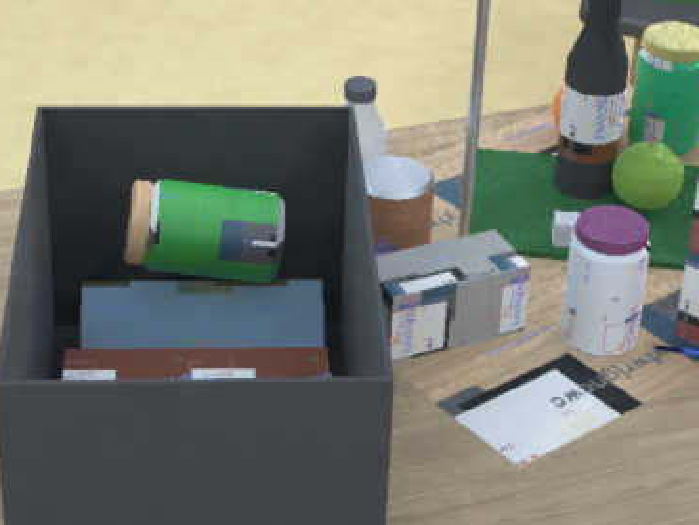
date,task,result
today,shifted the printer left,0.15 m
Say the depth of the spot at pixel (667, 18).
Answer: about 2.69 m
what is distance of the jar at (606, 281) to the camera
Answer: about 1.57 m
